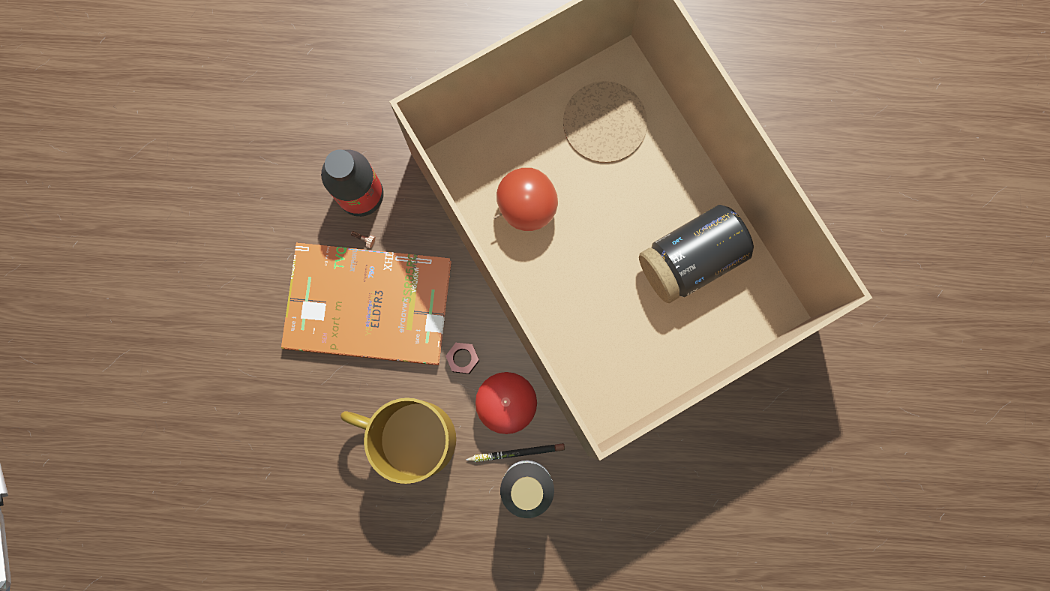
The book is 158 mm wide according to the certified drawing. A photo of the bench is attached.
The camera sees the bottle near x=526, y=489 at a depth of 1130 mm.
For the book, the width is 158 mm.
